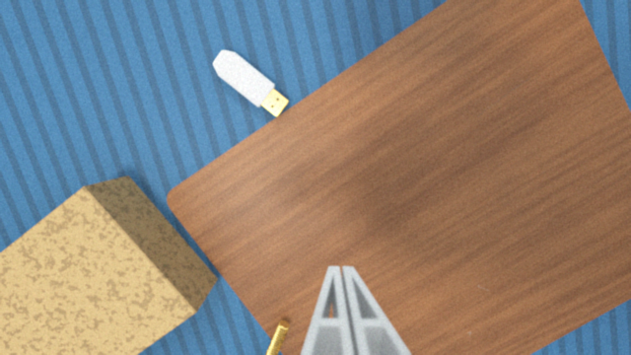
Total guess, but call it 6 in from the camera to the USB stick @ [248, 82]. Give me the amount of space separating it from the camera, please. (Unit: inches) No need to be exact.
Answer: 7 in.
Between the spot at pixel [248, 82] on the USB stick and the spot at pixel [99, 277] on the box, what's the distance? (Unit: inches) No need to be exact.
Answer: Close to 5 in.
